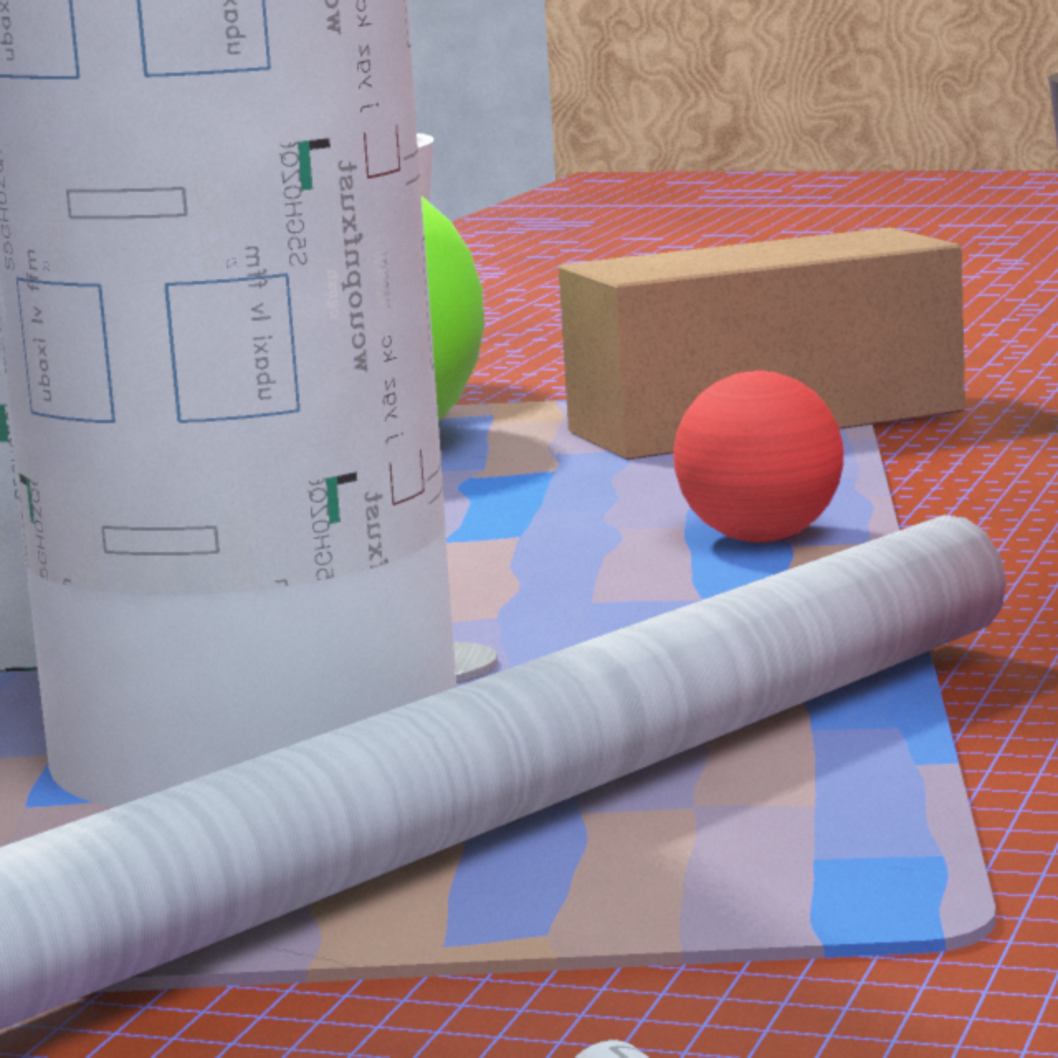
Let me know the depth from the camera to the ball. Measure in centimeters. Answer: 62.7 cm
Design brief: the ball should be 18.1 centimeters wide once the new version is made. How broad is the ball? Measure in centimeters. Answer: 3.9 cm
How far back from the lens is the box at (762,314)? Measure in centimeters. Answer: 74.5 cm
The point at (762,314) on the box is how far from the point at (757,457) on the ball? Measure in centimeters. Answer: 12.5 cm
